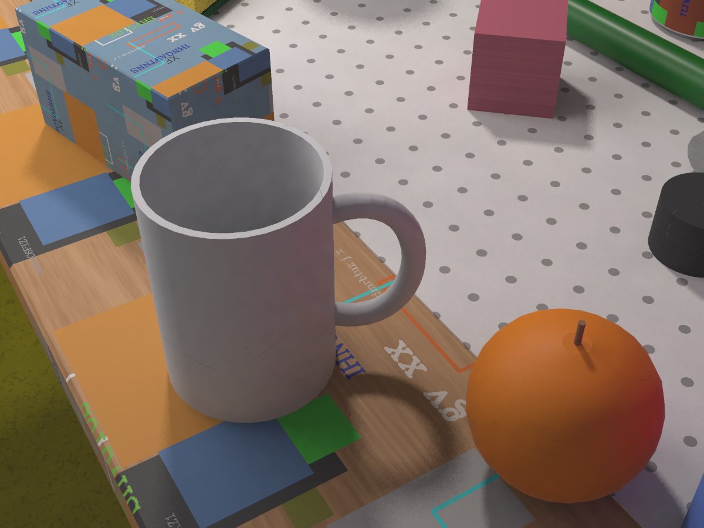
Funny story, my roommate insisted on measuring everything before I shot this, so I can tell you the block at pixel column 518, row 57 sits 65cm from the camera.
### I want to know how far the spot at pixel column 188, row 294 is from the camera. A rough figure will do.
About 42cm

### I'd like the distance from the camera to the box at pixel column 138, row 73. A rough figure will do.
About 56cm

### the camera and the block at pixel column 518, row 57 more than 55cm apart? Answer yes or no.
Yes

